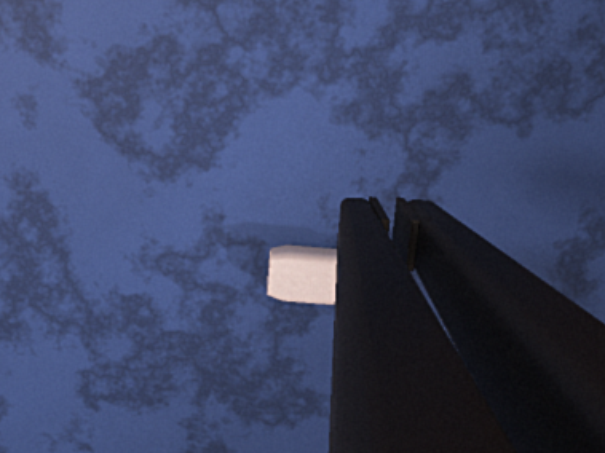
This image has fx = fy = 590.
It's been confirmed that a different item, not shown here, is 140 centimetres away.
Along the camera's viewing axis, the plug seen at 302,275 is 22.8 centimetres out.
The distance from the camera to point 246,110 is 21.5 centimetres.
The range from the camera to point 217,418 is 26.6 centimetres.
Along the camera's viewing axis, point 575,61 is 21.6 centimetres out.
